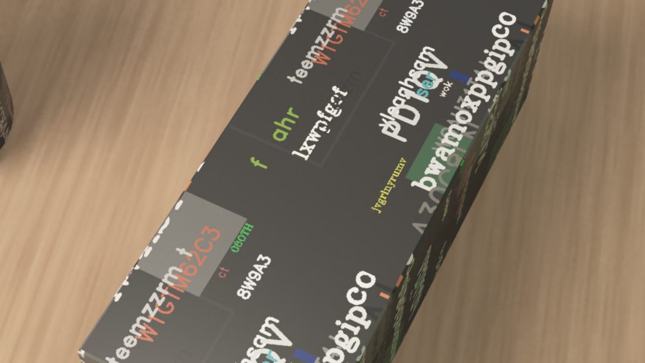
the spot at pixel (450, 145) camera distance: 402 millimeters.
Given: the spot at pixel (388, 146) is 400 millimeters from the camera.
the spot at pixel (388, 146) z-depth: 400 millimeters.
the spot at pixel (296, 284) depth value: 373 millimeters.
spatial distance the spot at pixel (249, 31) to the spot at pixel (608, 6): 151 millimeters.
